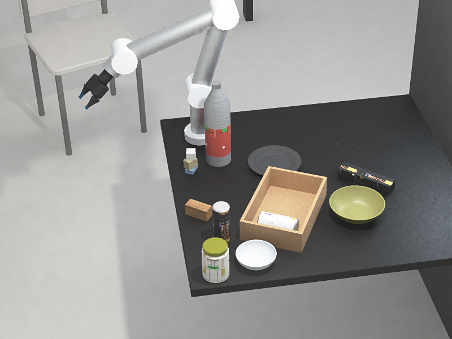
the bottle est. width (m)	0.09
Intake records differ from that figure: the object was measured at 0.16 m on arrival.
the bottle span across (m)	0.16
